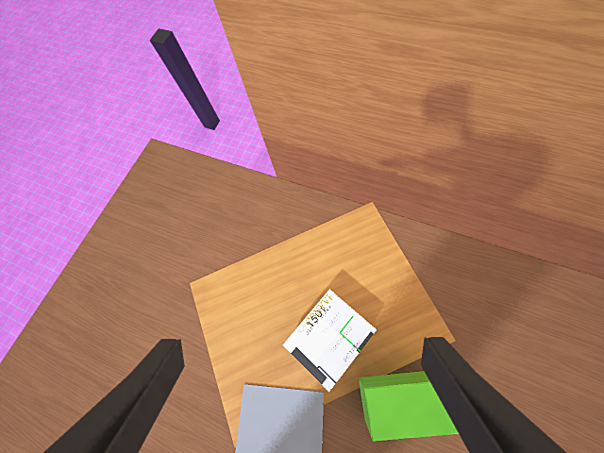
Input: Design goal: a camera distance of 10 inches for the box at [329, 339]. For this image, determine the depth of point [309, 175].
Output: Approx. 42.6 inches
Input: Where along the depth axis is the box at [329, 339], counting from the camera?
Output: Approx. 12.2 inches
